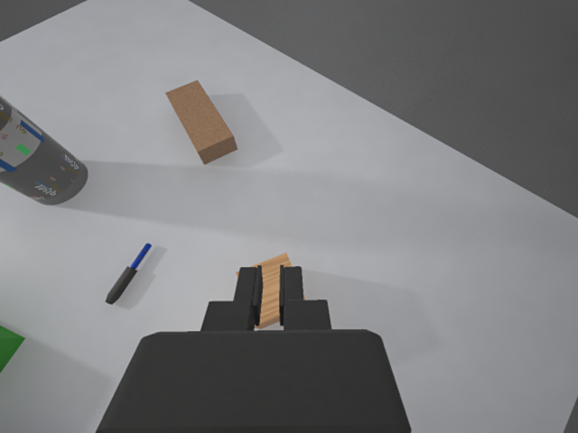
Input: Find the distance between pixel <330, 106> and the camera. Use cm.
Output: ~37.8cm.
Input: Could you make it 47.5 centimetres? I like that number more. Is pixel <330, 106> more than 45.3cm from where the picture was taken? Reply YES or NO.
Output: NO.
